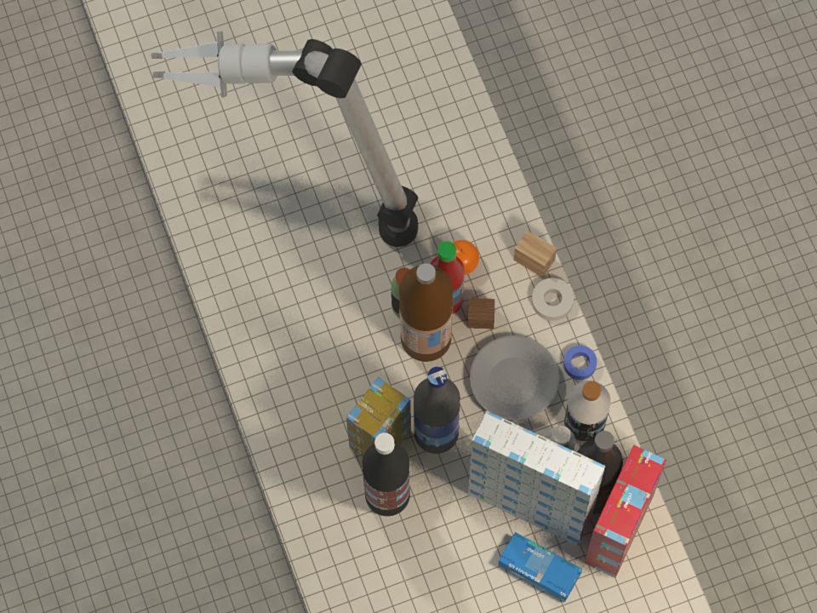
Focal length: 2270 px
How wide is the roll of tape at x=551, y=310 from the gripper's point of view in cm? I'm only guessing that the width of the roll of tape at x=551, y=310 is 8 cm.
7

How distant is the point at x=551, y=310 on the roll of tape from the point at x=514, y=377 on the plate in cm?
13

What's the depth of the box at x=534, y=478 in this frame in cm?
354

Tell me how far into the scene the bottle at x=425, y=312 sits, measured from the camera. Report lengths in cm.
367

